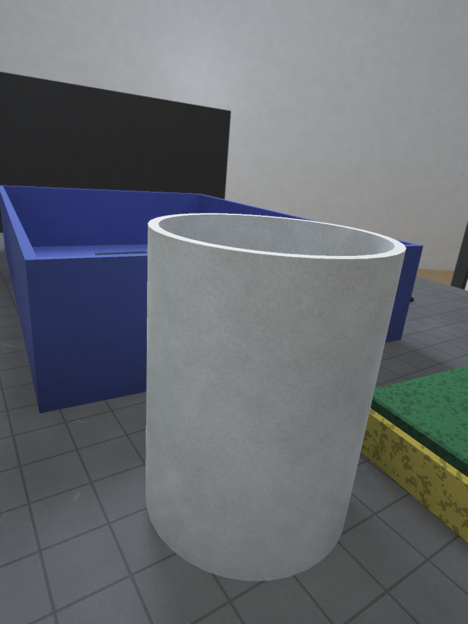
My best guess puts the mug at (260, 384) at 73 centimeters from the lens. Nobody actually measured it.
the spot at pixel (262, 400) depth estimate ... 10.4 centimeters
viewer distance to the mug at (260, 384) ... 10.2 centimeters
